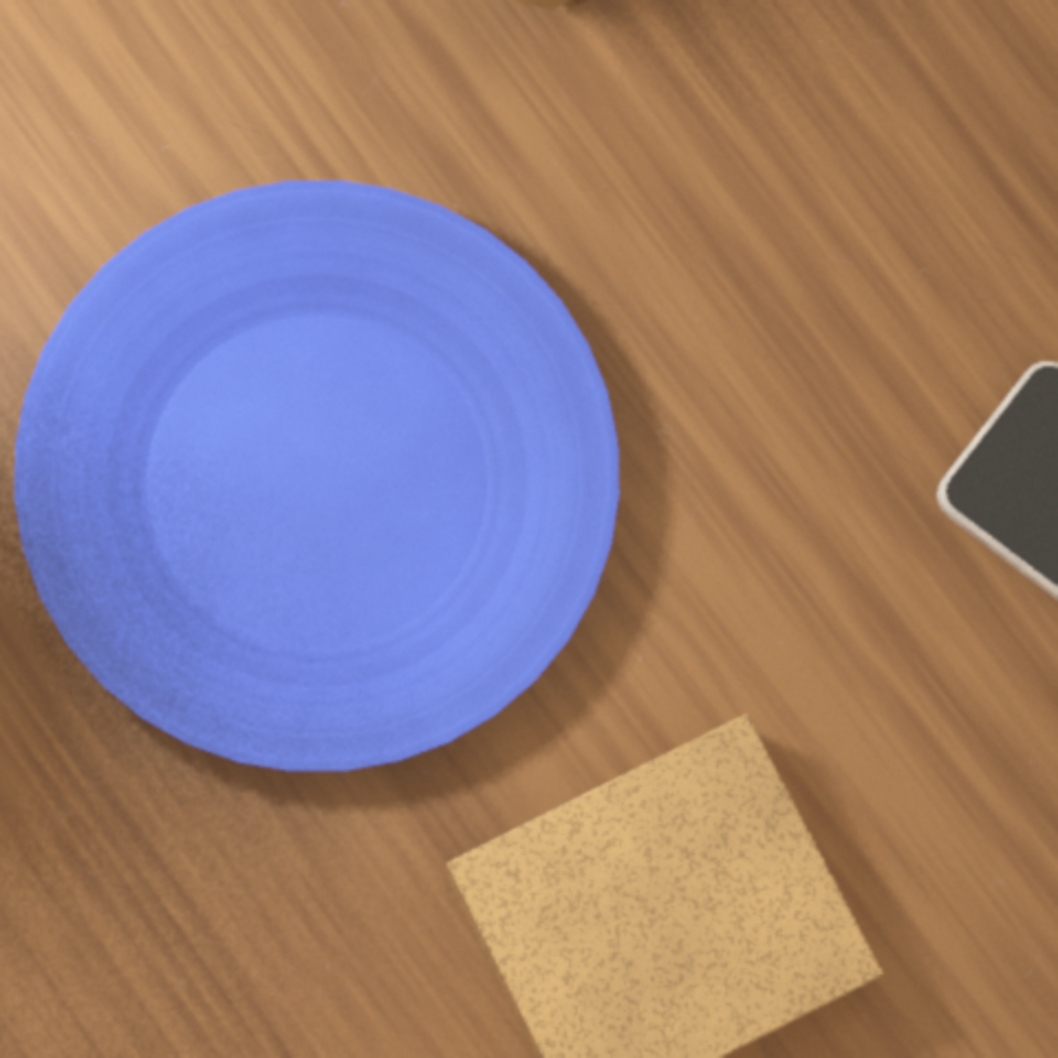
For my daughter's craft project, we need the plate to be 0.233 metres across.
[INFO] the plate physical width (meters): 0.21
